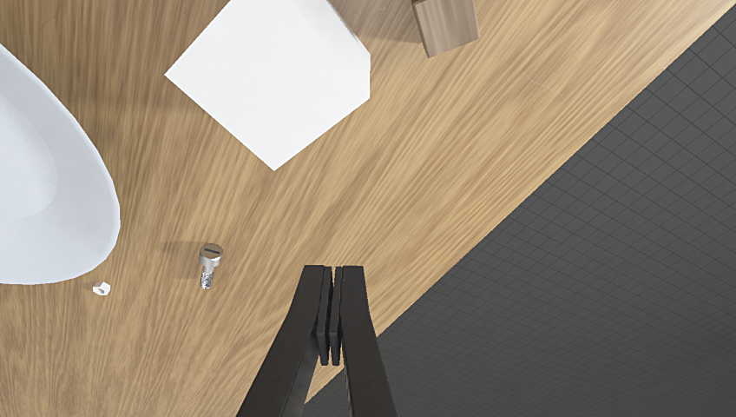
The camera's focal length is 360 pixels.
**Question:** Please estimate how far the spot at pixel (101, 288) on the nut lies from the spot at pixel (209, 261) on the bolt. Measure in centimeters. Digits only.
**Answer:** 10.8

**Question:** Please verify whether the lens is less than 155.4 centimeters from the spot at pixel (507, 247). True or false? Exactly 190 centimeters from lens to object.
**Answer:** False.

